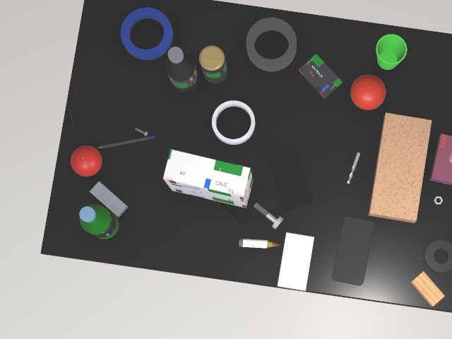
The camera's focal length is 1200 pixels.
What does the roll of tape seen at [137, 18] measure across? 0.11 m
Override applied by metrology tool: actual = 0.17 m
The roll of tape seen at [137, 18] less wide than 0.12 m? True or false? False
